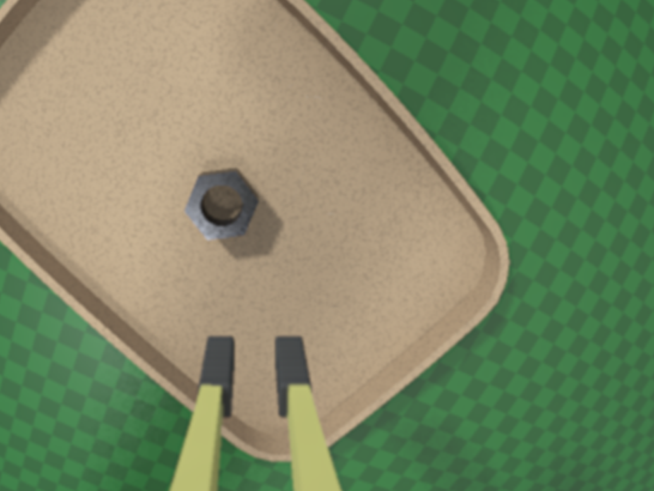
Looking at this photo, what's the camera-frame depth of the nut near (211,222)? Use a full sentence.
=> The camera is separated from the nut near (211,222) by 196 mm.
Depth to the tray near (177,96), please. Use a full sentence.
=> The range from the camera to the tray near (177,96) is 191 mm.
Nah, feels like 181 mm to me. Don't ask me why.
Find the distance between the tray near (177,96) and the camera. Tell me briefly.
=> The tray near (177,96) sits 191 mm from the camera.
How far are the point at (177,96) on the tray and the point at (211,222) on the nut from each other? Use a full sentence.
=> A string stretched from the point at (177,96) on the tray to the point at (211,222) on the nut would measure 53 mm.
